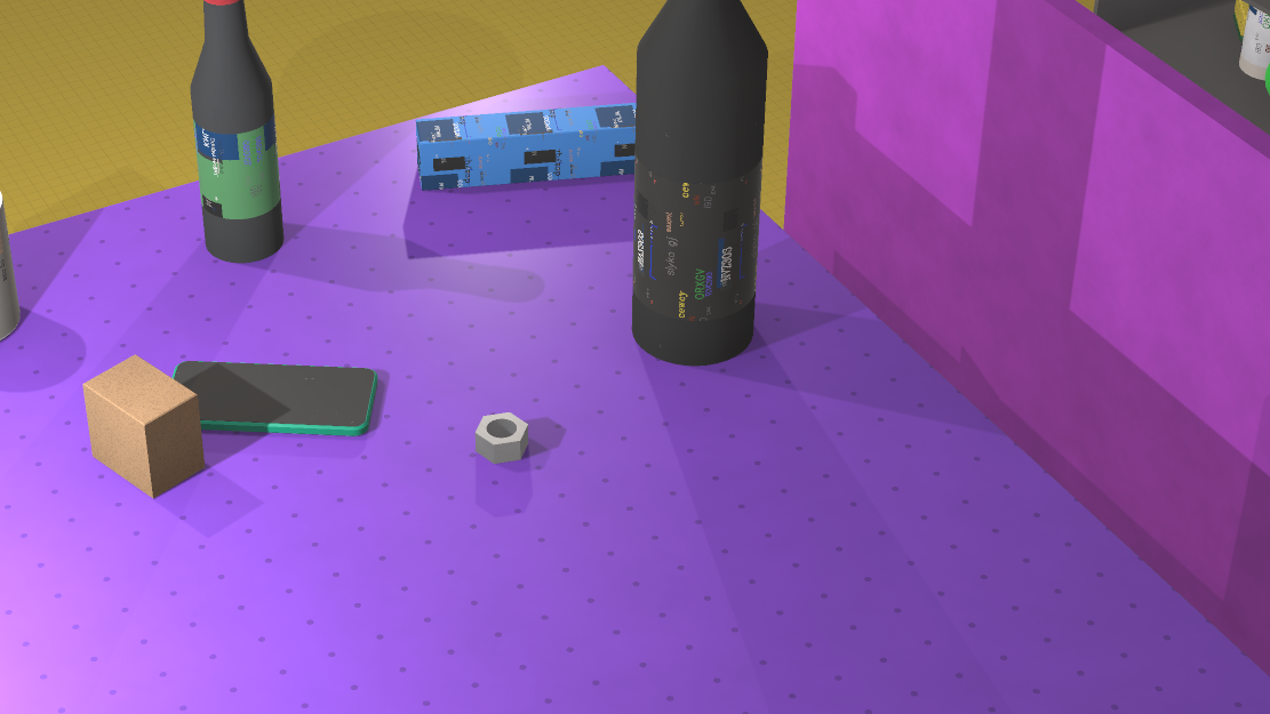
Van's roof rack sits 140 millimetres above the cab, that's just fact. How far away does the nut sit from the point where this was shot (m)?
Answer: 1.77 m.
